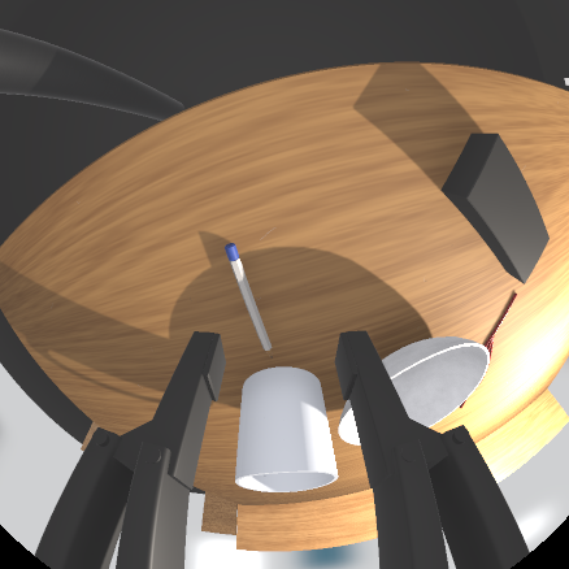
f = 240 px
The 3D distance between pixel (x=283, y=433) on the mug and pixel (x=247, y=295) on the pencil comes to 0.112 metres.
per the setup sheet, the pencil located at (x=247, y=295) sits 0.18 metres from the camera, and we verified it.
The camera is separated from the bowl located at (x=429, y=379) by 0.261 metres.
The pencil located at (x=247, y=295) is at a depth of 0.18 metres.
